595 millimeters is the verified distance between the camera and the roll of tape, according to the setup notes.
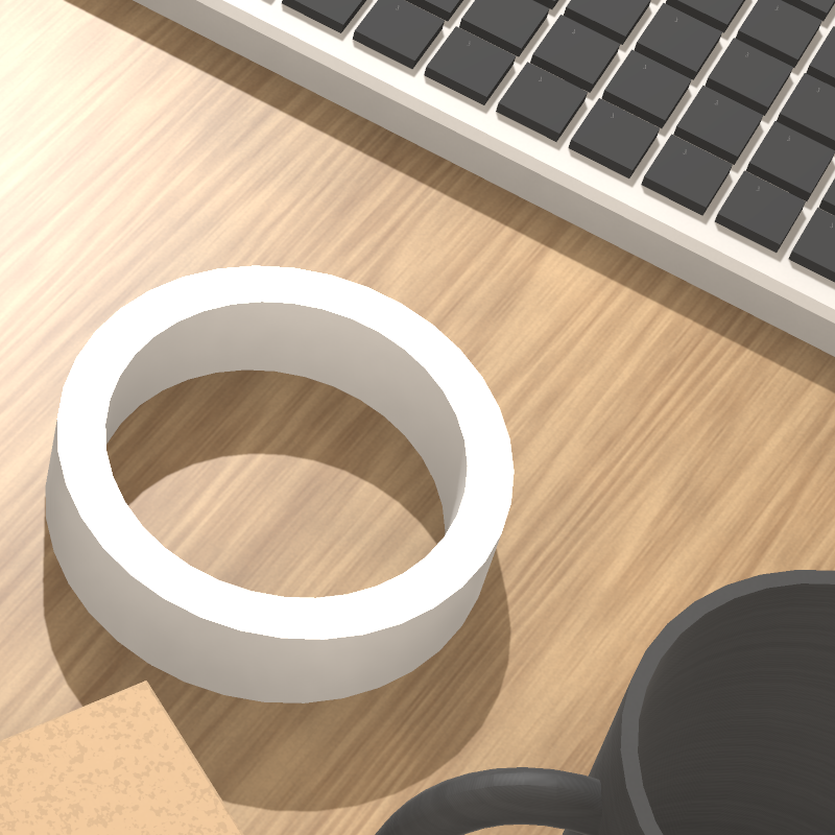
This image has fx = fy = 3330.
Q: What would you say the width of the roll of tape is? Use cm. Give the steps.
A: Depth = 59.5 cm (as stated)
Edges: (58, 412), (492, 556)
Apparent size = √((492 - 58)² + (556 - 412)²) = 457 px
Actual size = depth · apparent size / focal length = 59.5 · 457 / 3330 = 8.2 cm
